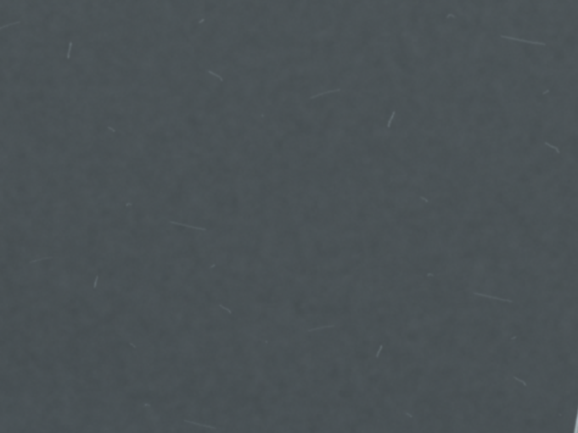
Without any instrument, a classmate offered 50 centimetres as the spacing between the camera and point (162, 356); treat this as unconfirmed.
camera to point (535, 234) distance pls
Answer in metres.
0.312 metres.
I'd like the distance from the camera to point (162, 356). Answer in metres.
0.371 metres.
